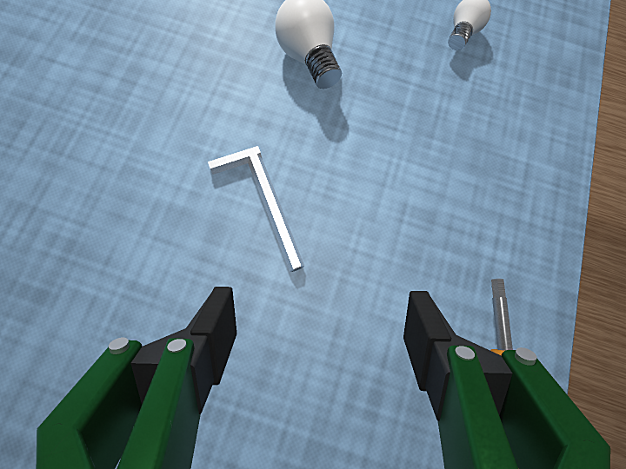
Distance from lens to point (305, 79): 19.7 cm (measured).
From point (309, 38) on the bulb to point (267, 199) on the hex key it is 8.4 cm.
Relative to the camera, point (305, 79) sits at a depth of 19.7 cm.
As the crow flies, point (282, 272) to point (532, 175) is 14.8 cm.
